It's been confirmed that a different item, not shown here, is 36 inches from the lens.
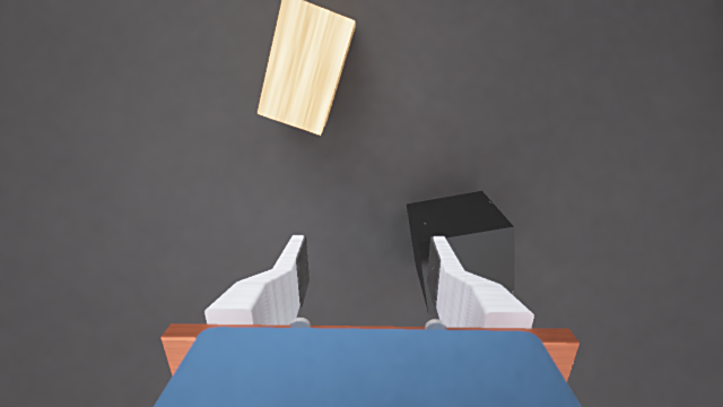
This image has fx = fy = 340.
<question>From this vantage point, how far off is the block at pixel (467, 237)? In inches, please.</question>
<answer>The block at pixel (467, 237) has a depth from the camera of 5.6 inches.</answer>
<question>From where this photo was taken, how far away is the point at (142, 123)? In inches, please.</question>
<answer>The range from the camera to the point at (142, 123) is 6.3 inches.</answer>
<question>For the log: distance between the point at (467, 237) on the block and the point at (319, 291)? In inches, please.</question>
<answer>The 3D distance between the point at (467, 237) on the block and the point at (319, 291) comes to 3.9 inches.</answer>
